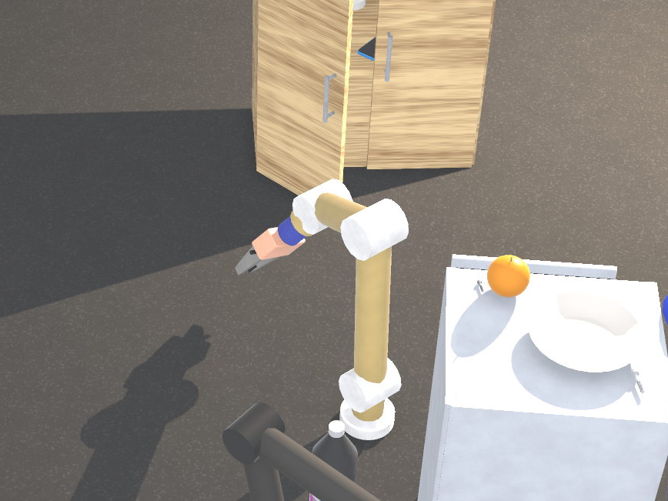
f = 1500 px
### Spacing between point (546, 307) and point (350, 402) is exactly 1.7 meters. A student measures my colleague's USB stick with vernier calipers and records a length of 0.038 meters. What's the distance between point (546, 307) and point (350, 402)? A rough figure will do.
Based on your figure, 1.7 meters.

